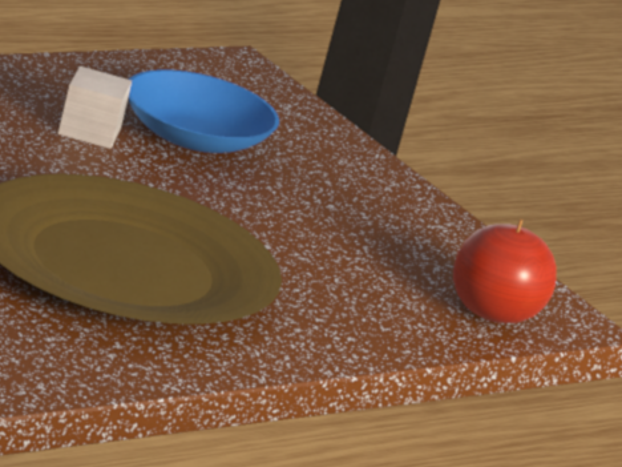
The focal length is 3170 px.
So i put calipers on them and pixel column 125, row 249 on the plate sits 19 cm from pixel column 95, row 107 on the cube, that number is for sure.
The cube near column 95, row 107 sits 241 cm from the camera.
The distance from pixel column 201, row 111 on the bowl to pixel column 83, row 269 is 34 cm.
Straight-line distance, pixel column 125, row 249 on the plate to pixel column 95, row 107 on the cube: 19 cm.
